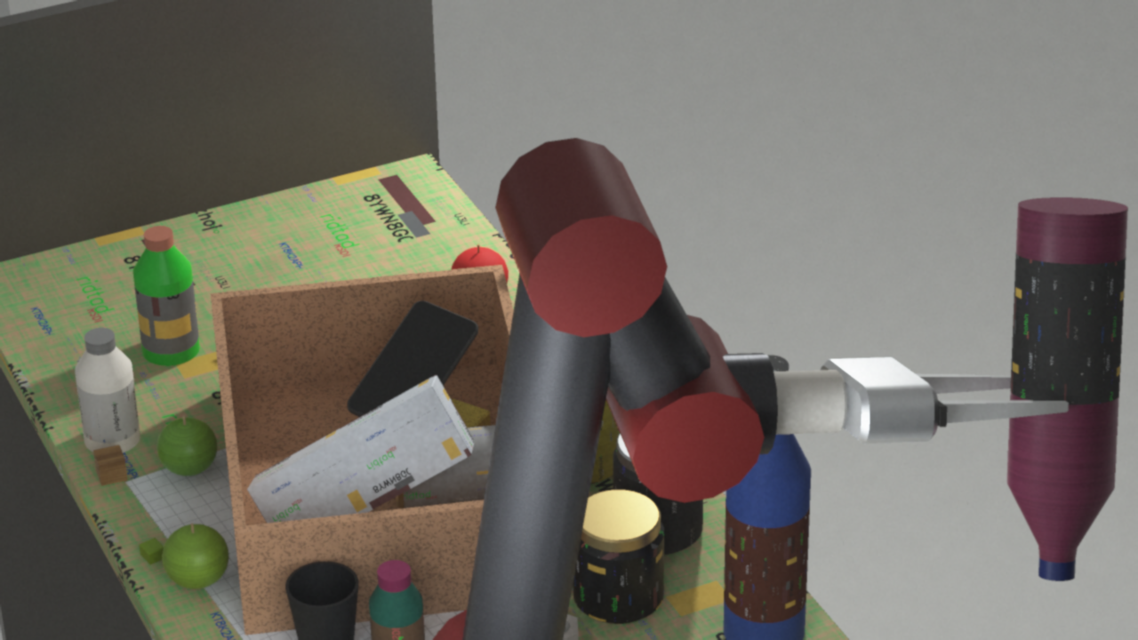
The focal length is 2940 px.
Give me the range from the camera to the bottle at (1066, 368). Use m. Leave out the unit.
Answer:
2.36
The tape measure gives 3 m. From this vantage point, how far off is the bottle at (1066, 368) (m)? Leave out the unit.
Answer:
3
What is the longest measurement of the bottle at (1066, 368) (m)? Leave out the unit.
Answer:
0.4
